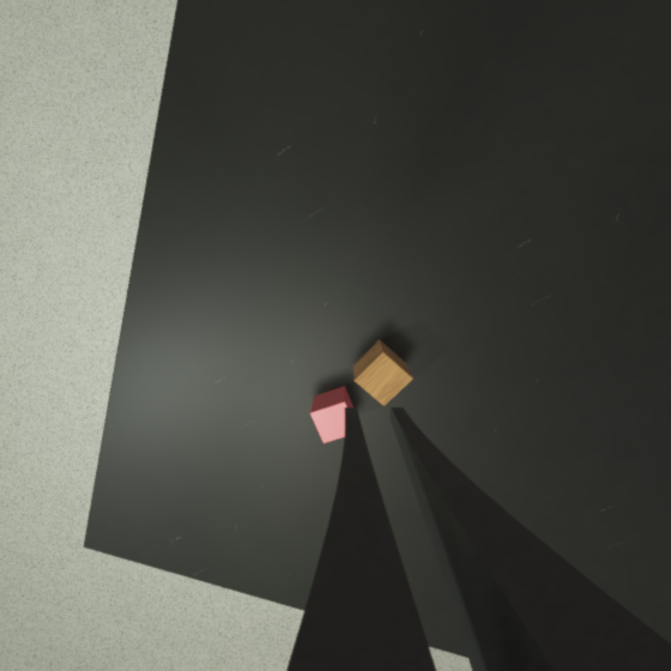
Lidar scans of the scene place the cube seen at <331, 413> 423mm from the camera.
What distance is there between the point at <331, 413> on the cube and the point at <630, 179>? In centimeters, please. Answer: 44 cm
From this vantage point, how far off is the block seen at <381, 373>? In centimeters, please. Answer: 40.1 cm from the camera.
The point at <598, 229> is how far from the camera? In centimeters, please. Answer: It's 39.5 cm away.
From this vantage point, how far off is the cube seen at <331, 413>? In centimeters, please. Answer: The stated value is 42.3 cm.
